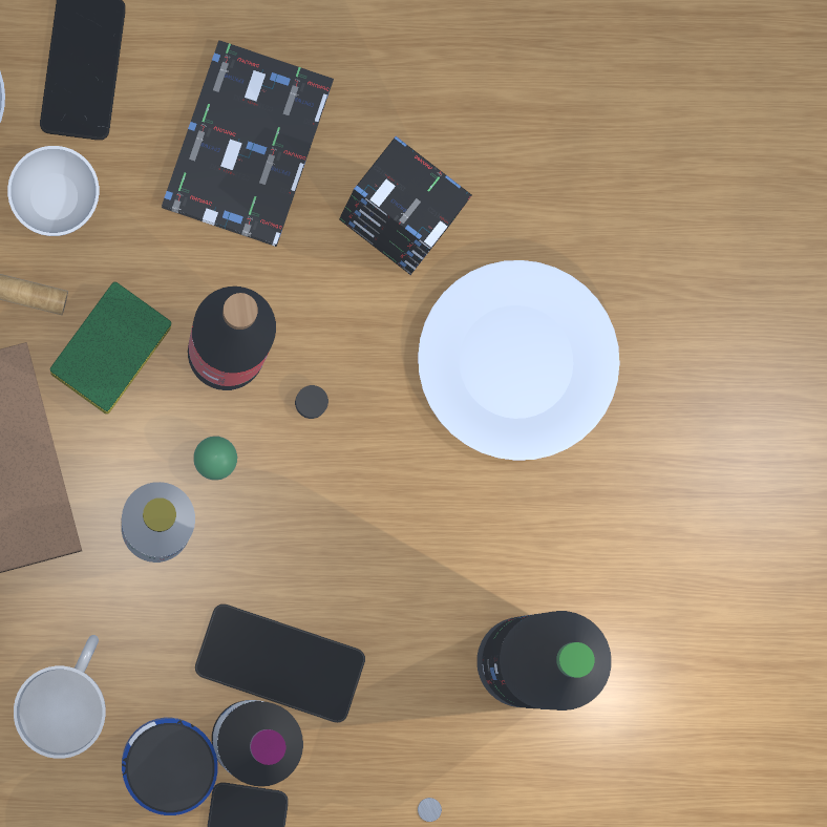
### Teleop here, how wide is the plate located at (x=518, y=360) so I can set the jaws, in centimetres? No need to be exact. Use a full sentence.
For the plate located at (x=518, y=360), the width is 19 cm.

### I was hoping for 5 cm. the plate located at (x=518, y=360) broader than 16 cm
yes

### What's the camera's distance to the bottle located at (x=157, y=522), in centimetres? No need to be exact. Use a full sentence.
The distance from the camera to the bottle located at (x=157, y=522) is 240 cm.

